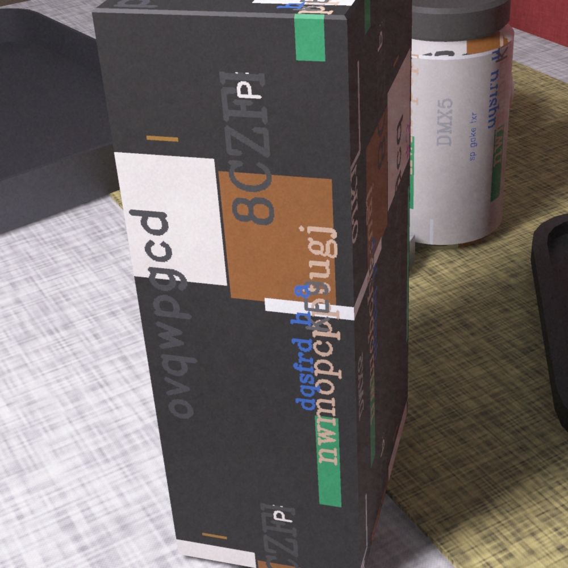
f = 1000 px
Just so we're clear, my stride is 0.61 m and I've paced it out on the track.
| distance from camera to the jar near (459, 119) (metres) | 0.46 |
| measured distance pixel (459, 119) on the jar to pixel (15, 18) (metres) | 0.47 |
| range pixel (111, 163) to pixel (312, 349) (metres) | 0.32 |
